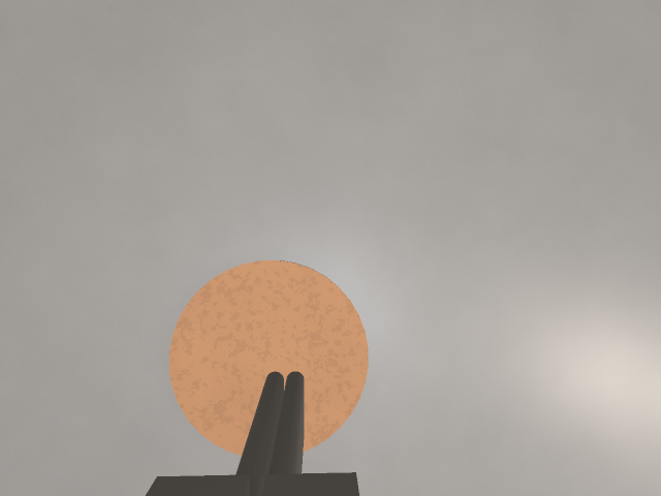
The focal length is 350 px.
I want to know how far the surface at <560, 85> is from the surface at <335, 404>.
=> 19 centimetres
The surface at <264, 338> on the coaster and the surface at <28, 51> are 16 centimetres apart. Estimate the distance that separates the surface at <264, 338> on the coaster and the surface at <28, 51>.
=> 16 centimetres
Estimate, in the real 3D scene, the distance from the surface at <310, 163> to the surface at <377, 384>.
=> 10 centimetres
